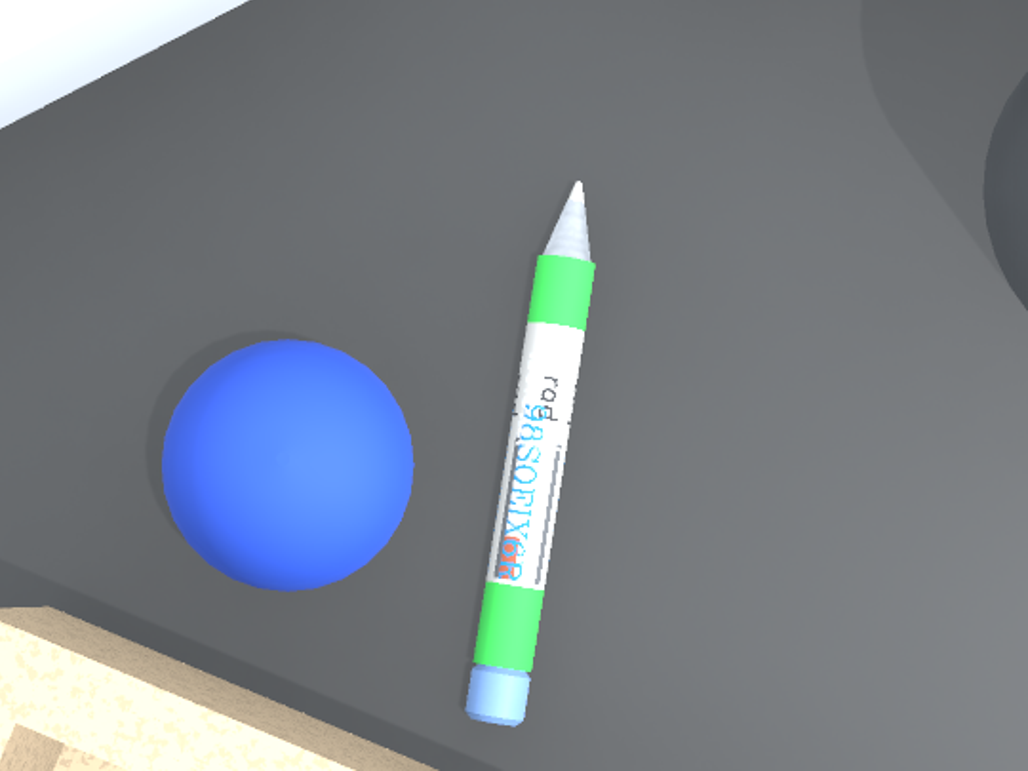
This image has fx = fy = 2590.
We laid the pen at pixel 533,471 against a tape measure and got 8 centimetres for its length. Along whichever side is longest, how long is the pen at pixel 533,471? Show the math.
Physical size = 8.0 cm (from the question)
Answer: 8.0 cm
